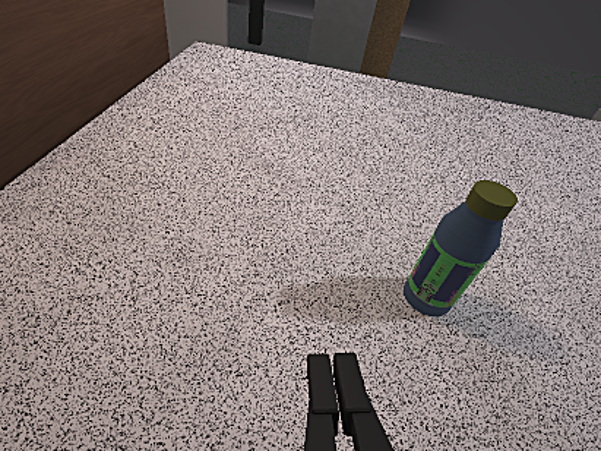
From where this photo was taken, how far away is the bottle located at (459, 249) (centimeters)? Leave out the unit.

26.7

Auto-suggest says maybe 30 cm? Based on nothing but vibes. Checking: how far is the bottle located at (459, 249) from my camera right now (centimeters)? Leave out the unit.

26.7

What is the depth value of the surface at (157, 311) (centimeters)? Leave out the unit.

28.4

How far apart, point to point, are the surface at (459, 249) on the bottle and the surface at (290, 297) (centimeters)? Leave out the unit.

14.3

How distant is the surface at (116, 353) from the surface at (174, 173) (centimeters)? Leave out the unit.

22.9

